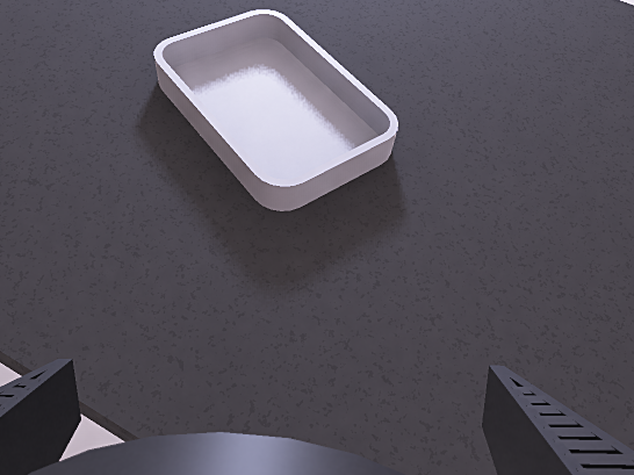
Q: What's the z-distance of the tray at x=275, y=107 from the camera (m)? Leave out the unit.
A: 0.47
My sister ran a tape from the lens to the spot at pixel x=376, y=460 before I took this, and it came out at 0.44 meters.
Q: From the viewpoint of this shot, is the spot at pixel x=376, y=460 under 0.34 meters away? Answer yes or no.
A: no
